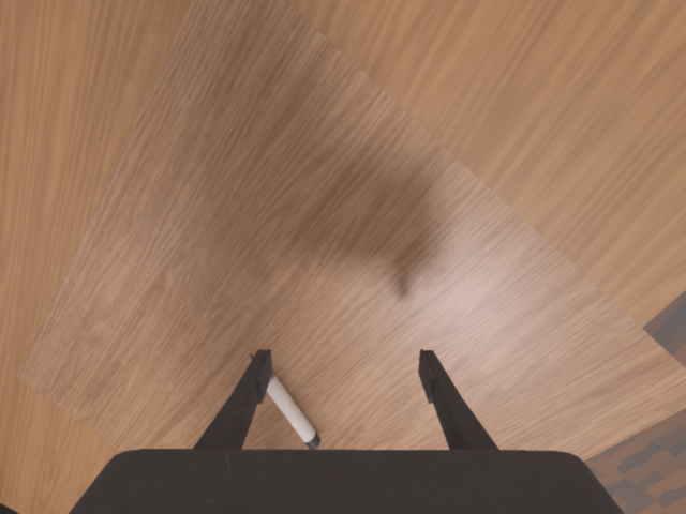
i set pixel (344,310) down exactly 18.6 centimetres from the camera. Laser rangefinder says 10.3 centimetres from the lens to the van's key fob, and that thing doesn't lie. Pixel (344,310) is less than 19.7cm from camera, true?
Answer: yep
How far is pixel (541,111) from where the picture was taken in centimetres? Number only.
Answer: 13.8
